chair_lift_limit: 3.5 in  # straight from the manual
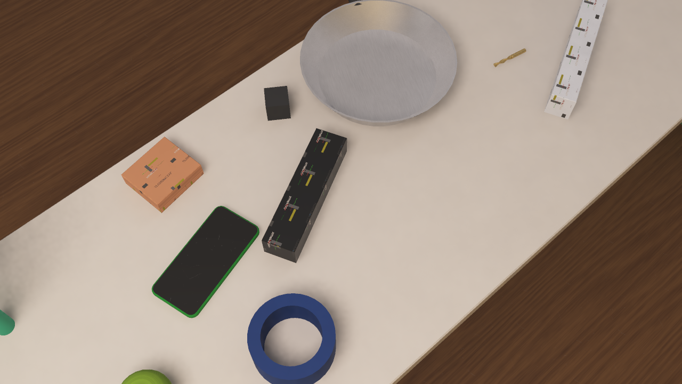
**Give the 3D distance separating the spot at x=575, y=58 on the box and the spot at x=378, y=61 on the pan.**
Estimated: 11.9 in.

